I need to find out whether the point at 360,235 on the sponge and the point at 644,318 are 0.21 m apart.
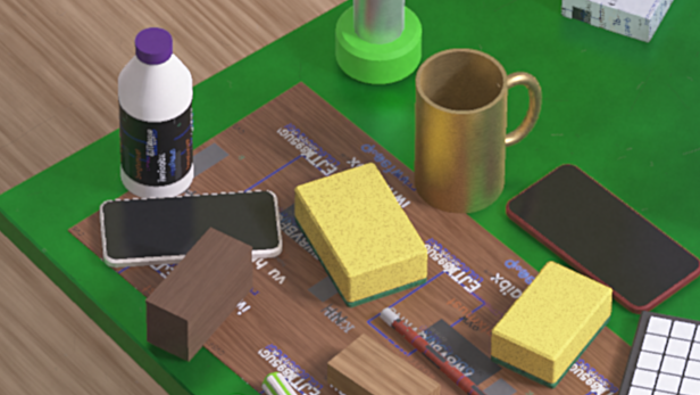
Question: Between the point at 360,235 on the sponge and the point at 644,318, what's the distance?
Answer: About 0.23 m, straight-line.

